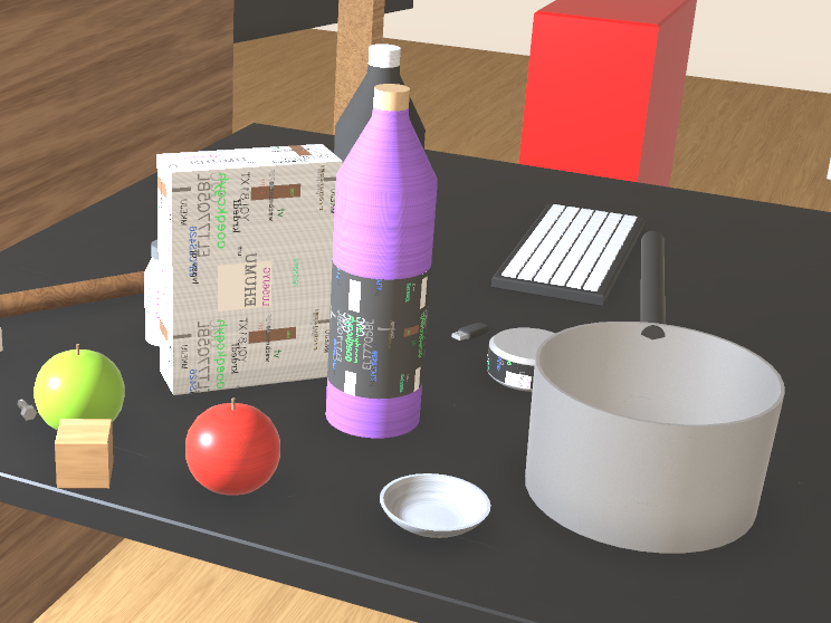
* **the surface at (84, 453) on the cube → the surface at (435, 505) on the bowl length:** 11.5 inches
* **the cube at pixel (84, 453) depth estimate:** 44 inches
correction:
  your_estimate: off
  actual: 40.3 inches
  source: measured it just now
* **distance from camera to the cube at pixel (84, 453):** 40.3 inches
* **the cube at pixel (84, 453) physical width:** 1.7 inches
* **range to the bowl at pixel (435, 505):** 40.4 inches
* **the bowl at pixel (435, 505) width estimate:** 3.1 inches
